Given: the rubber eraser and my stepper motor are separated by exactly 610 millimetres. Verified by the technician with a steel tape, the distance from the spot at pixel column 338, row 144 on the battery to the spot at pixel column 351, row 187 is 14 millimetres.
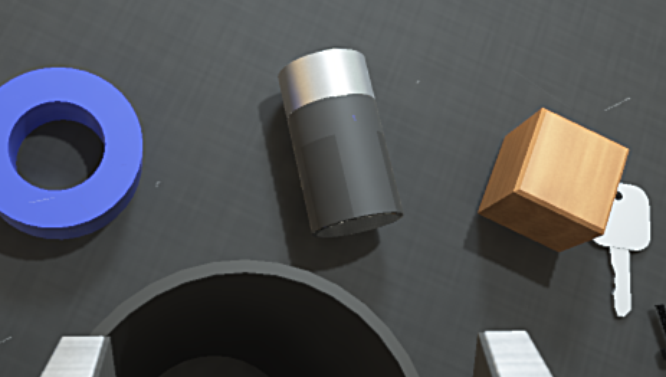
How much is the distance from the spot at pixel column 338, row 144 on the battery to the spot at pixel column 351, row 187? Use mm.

The segment joining the spot at pixel column 338, row 144 on the battery and the spot at pixel column 351, row 187 has a length of 14 millimetres.

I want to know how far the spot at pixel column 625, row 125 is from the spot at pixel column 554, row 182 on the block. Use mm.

In the real scene, the spot at pixel column 554, row 182 on the block and the spot at pixel column 625, row 125 are separated by 65 millimetres, point to point.

